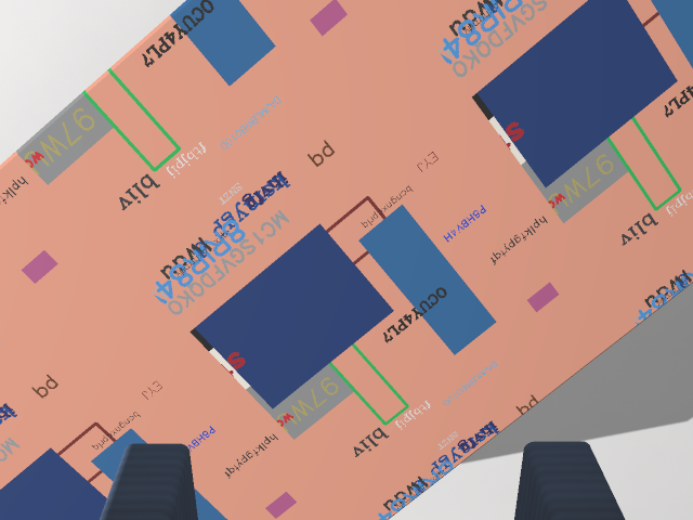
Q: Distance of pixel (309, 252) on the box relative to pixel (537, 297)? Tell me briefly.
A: They're about 5.9 centimetres apart.
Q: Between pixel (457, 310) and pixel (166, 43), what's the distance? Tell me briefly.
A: Around 9.2 centimetres, point to point.
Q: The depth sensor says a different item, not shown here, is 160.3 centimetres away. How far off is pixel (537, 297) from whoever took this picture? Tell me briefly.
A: About 18.5 centimetres.
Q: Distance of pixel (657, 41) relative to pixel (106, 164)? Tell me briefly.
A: Around 12.8 centimetres.
